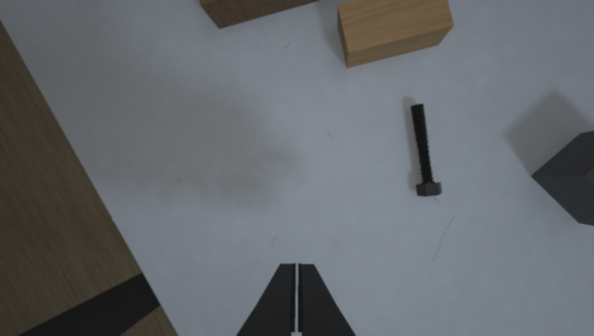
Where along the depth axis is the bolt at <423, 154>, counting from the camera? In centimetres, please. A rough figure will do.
17
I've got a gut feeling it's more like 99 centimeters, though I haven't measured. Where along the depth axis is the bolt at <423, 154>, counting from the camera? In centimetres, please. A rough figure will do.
17
